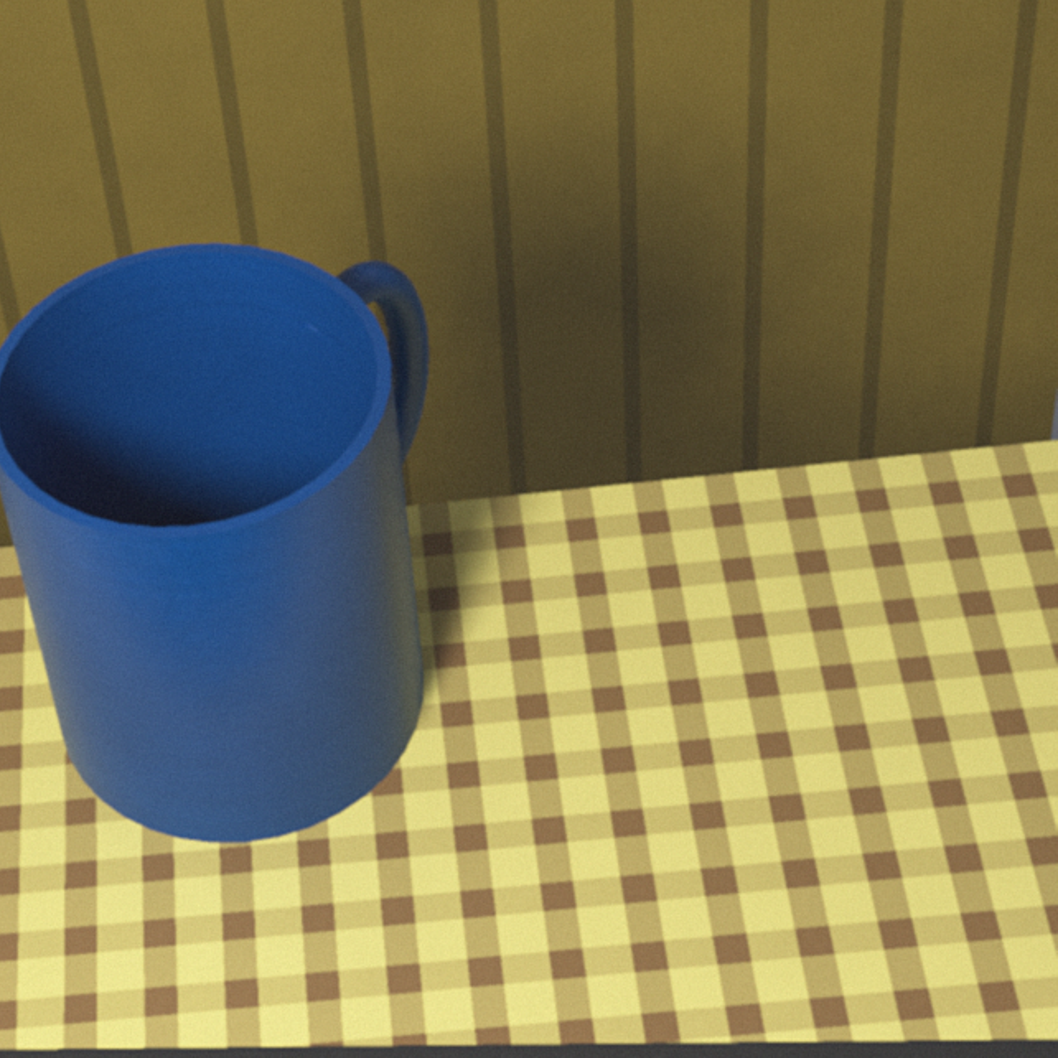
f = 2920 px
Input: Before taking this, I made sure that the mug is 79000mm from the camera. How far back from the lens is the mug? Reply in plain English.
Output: I think there's been a mix-up: it looks like 637mm, not 79000mm.
